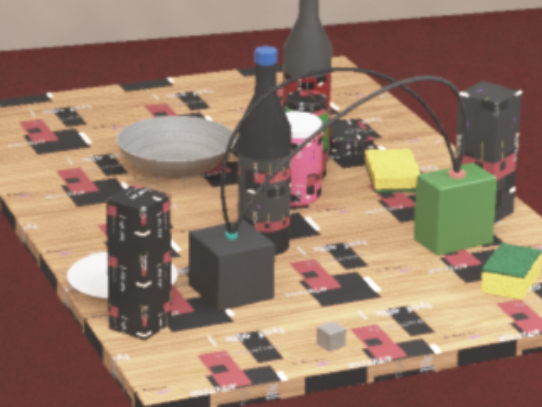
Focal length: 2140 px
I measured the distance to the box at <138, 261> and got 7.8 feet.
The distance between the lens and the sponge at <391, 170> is 9.2 feet.
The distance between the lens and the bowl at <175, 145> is 9.6 feet.
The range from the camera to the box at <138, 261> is 7.8 feet.
